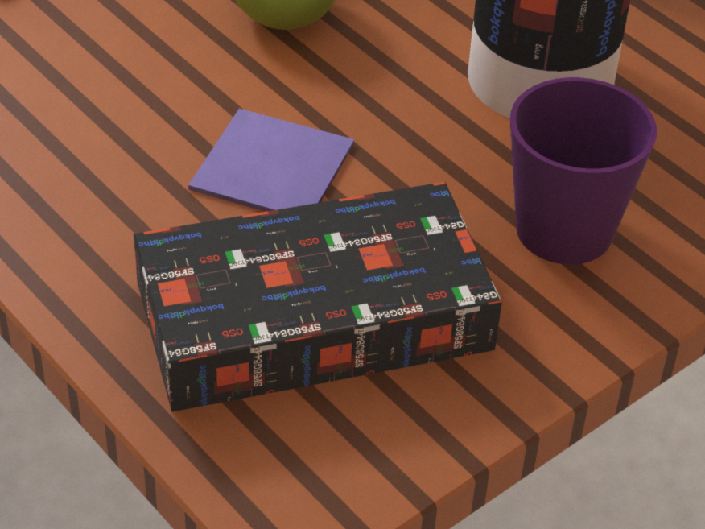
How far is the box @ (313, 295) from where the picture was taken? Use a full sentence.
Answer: The camera is separated from the box @ (313, 295) by 0.804 m.
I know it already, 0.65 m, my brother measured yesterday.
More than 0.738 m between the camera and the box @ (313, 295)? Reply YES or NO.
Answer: NO
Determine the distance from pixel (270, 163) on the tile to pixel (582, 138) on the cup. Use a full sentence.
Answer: A string stretched from pixel (270, 163) on the tile to pixel (582, 138) on the cup would measure 0.141 m.
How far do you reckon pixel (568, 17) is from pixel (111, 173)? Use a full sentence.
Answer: The 3D distance between pixel (568, 17) and pixel (111, 173) comes to 0.217 m.
